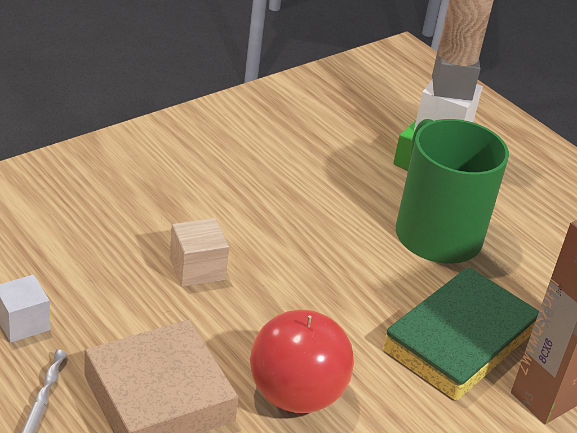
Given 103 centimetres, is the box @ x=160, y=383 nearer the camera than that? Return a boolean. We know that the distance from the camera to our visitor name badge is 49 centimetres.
True.

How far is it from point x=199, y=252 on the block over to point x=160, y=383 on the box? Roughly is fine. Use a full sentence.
The vector from point x=199, y=252 on the block to point x=160, y=383 on the box has a length of 14 centimetres.

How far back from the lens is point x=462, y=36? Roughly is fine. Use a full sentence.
The depth of point x=462, y=36 is 100 centimetres.

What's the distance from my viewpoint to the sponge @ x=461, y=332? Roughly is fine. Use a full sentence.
The distance from the camera to the sponge @ x=461, y=332 is 89 centimetres.

